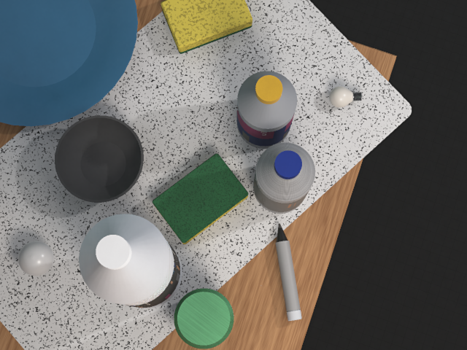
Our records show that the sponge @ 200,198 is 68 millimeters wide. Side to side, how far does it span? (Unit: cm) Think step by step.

Physical size = 6.8 cm (given)
So the width is 6.8 cm.
